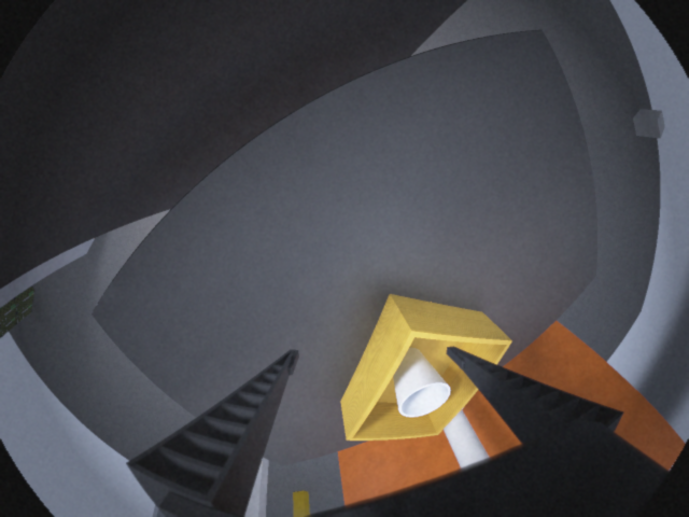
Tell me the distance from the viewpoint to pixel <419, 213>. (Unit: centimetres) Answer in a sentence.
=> Measured from the camera, pixel <419, 213> is 26.6 centimetres away.
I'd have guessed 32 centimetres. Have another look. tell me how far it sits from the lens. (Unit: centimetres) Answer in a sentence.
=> The camera depth at pixel <419, 213> is 26.6 centimetres.
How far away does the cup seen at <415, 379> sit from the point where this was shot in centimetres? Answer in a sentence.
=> The cup seen at <415, 379> has a depth from the camera of 26.4 centimetres.
